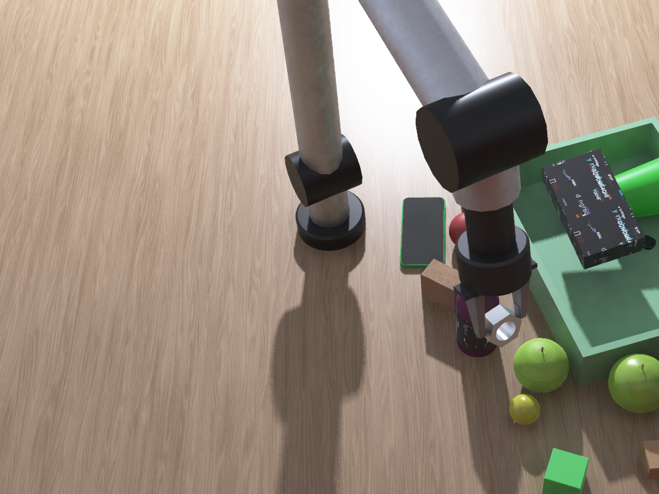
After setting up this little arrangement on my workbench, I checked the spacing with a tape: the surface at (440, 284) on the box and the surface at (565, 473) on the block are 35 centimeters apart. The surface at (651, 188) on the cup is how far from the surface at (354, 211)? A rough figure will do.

47 centimeters

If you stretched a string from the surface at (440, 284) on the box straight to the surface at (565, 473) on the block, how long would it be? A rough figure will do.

35 centimeters

